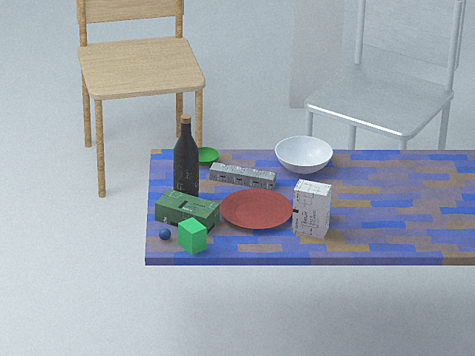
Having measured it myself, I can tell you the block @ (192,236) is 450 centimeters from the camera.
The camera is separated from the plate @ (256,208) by 478 centimeters.
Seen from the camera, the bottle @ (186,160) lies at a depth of 467 centimeters.
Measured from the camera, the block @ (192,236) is 450 centimeters away.
